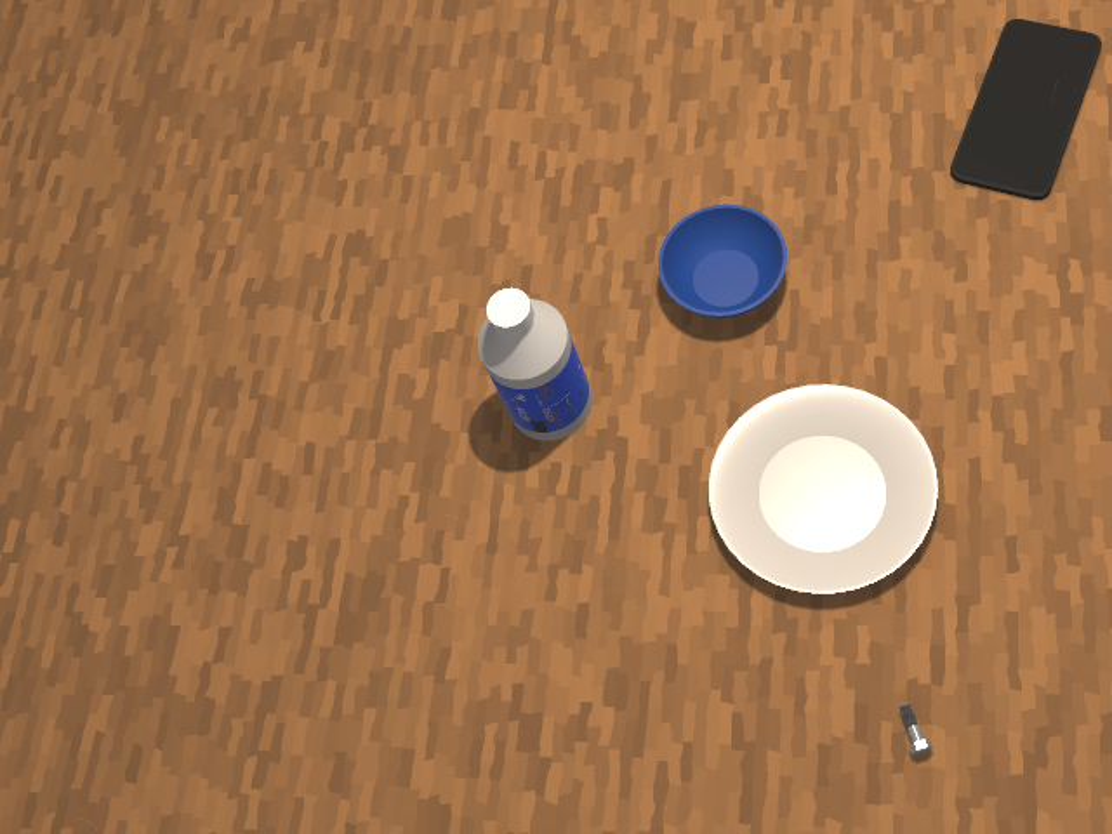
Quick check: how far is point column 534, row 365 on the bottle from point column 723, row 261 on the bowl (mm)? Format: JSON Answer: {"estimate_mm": 209}
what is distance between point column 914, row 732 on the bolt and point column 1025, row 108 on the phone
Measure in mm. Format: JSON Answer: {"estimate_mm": 493}
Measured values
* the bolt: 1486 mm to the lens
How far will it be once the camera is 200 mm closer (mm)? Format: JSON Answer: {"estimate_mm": 1286}
